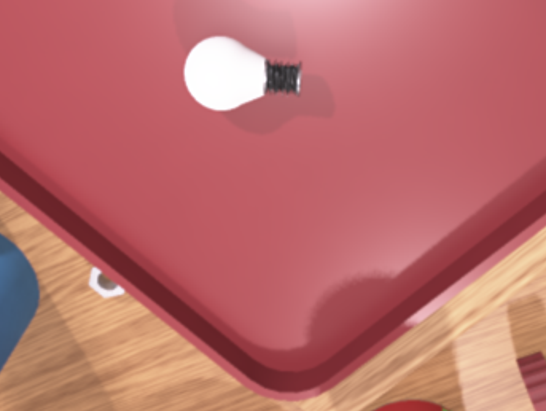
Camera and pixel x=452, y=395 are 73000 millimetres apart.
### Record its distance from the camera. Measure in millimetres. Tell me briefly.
73000 millimetres can't be right. It looks like about 462 millimetres.

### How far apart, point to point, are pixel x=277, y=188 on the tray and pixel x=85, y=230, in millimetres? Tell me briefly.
Estimated: 105 millimetres.

